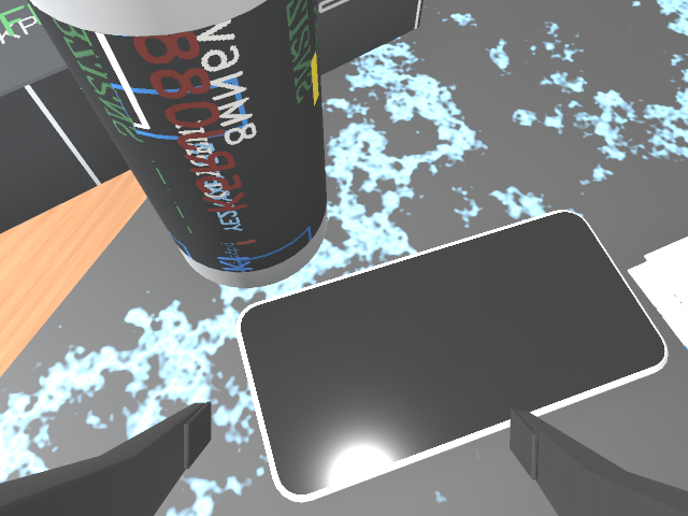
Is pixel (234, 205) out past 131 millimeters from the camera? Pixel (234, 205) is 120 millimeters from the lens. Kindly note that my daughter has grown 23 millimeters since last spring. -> no
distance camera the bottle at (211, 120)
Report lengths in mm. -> 95 millimeters
